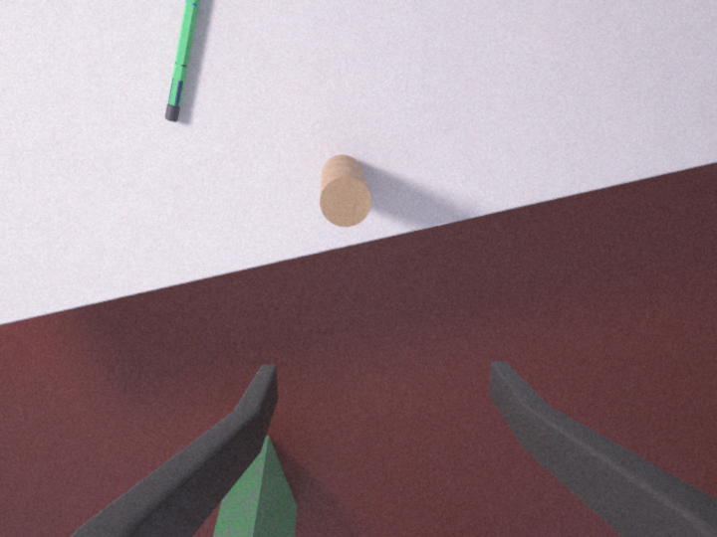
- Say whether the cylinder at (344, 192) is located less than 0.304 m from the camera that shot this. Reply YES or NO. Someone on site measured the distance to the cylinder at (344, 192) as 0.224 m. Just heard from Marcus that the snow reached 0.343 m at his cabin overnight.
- YES
